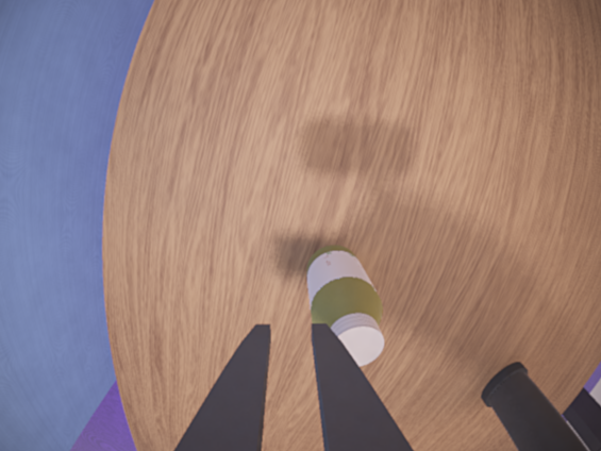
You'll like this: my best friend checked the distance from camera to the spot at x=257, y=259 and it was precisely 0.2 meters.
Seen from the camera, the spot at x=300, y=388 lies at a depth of 0.238 meters.
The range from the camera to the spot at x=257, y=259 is 0.2 meters.
